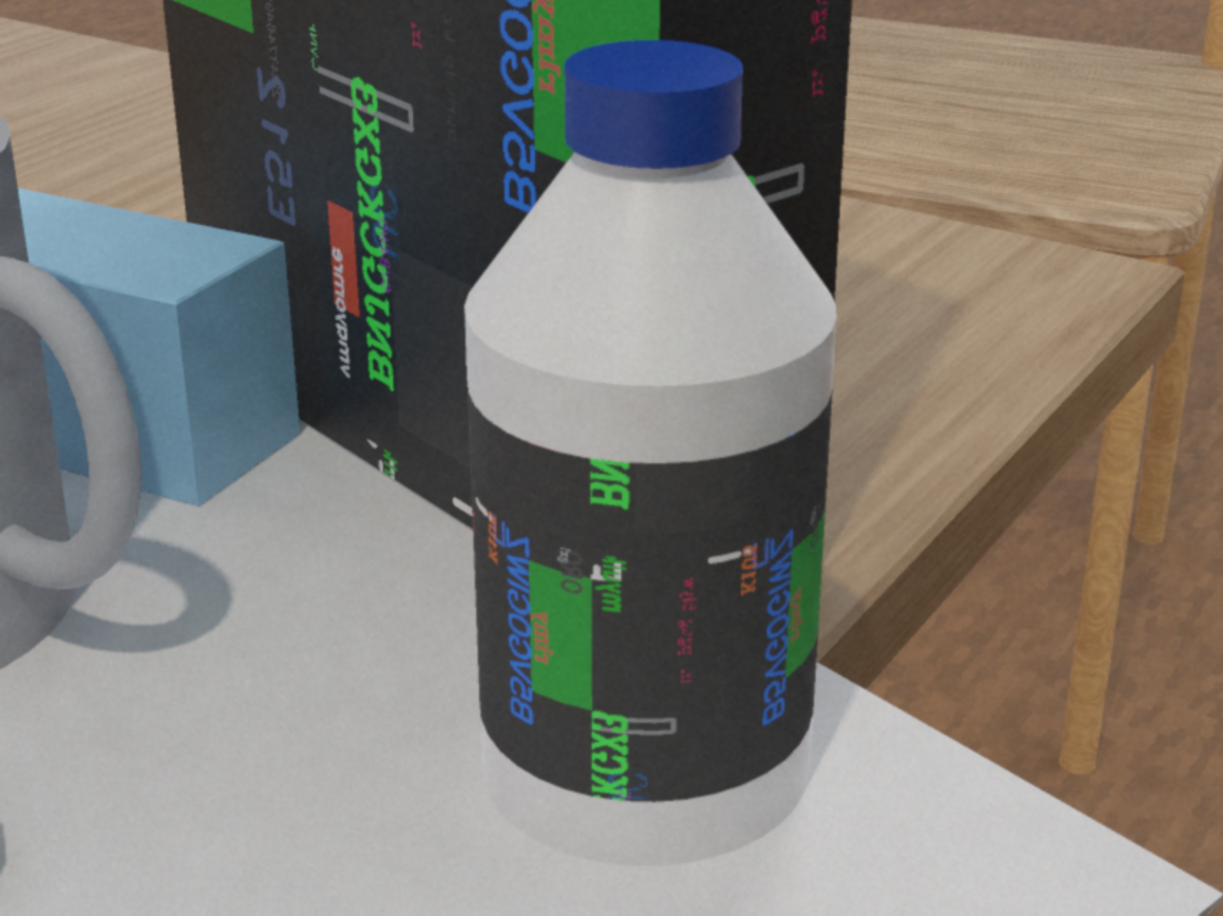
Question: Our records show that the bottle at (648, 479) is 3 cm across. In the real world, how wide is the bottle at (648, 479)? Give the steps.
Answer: Physical size ≈ 3.0 cm (as stated)
No estimate is needed, so the answer is 3.0 cm.
